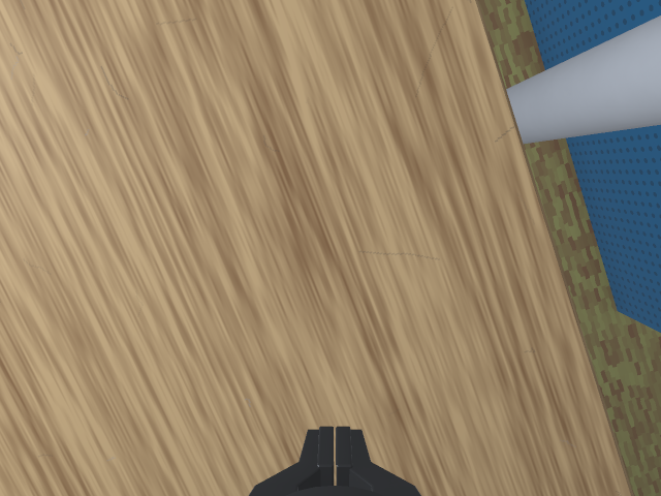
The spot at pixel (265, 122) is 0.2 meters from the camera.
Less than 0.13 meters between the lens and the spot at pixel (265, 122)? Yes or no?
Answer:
No.
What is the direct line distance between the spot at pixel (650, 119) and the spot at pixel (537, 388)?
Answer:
0.274 meters.
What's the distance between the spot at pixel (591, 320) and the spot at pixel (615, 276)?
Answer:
0.094 meters.
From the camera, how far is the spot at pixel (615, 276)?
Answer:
0.8 meters.
